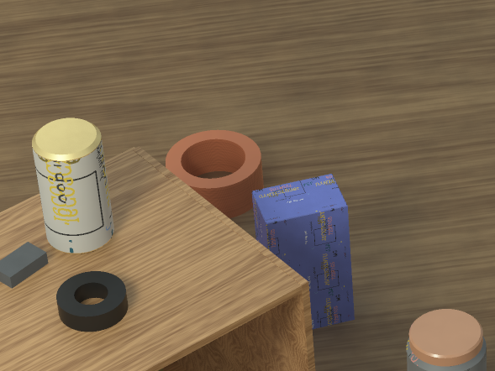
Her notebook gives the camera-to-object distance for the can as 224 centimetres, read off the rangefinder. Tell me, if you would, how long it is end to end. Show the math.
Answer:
Depth ≈ 224.0 cm (as stated)
Opposite edges: (63, 118), (82, 253)
Size in the image = sqrt((82 - 63)^2 + (253 - 118)^2) = 136 px
Focal length ≈ 2430 px
True size = depth * size in the image / focal length = 224.0 * 136 / 2430 = 12.5 cm
